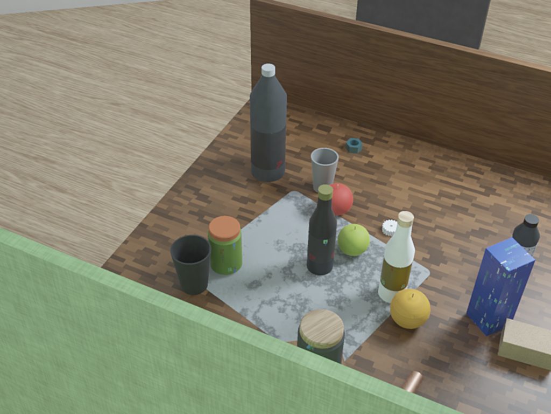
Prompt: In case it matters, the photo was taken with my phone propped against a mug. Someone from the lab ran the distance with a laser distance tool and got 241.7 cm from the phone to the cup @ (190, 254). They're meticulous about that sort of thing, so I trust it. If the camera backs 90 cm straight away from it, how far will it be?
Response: 331.7 cm

